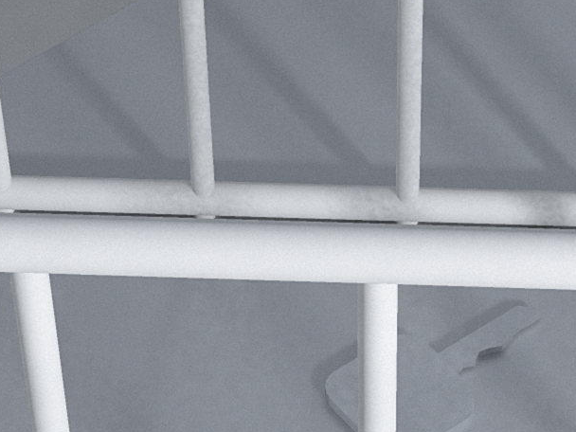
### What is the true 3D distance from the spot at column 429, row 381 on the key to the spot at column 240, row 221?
247 millimetres

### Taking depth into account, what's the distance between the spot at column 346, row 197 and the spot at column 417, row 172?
18 millimetres

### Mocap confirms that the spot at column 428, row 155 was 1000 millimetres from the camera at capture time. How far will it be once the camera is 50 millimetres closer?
950 millimetres

